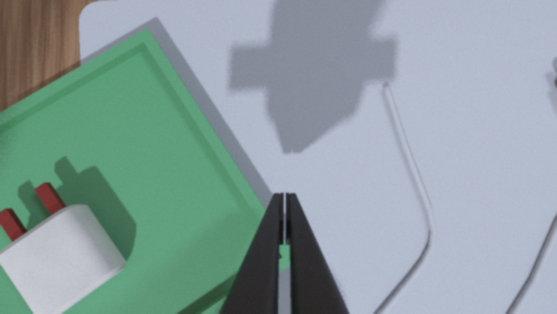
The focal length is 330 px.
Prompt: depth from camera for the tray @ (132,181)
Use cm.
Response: 17.8 cm

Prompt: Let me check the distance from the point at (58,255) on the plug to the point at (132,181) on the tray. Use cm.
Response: 4.7 cm

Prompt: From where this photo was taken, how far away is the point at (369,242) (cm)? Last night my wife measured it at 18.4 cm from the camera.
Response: 18.4 cm

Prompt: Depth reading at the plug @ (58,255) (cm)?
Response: 15 cm

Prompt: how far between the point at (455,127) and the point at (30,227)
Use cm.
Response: 24.2 cm

